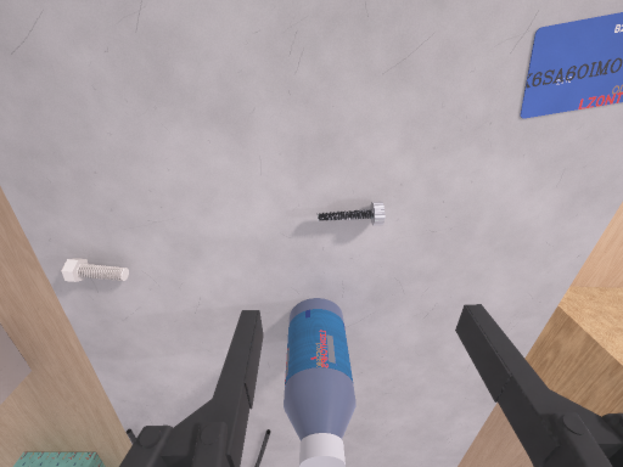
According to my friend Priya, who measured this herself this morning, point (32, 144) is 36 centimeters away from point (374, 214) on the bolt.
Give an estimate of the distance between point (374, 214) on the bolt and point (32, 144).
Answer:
36 centimeters
